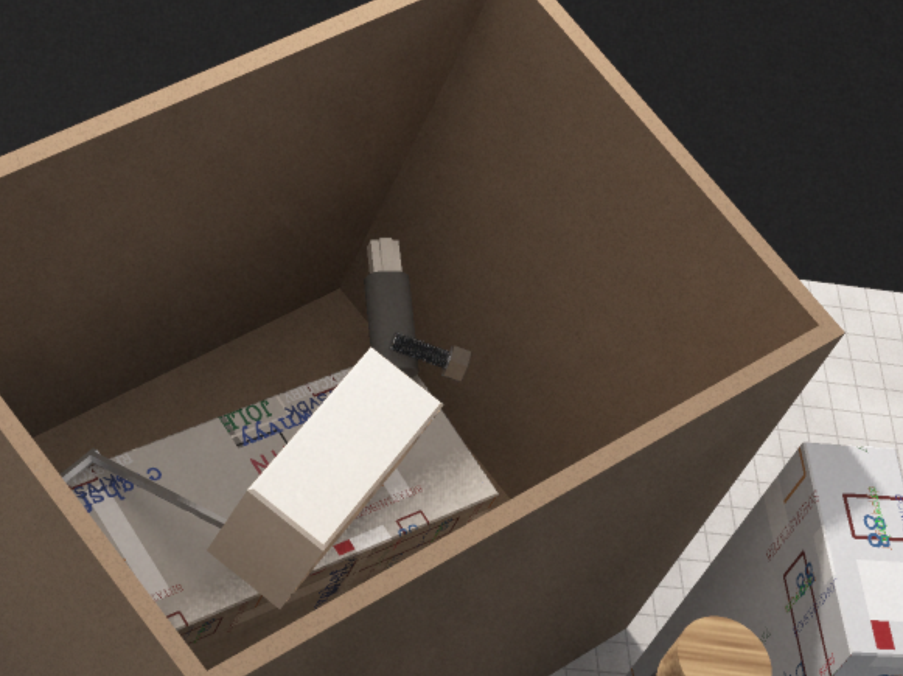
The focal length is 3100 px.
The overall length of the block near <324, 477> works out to 0.093 meters.
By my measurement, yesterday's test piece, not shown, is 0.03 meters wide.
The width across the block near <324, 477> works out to 0.034 meters.
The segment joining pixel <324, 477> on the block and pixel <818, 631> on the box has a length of 0.188 meters.
